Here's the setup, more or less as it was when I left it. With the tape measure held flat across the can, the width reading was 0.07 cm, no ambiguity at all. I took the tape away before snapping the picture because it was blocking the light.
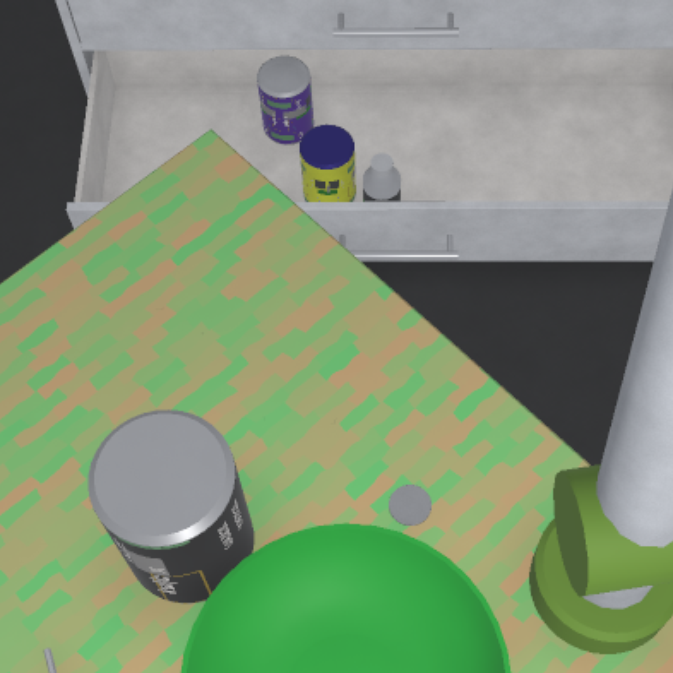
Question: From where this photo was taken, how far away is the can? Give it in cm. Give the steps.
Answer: 0.07 cm can't be right, so I'll go by the picture.
Real span ≈ 6.9 cm
Opposite edges: (115, 542), (234, 467)
Apparent span = √((234 - 115)² + (542 - 467)²) = 141 px
Focal length ≈ 1160 px
Depth = focal length · real span / apparent span = 1160 · 6.9 / 141 = 56.8 cm
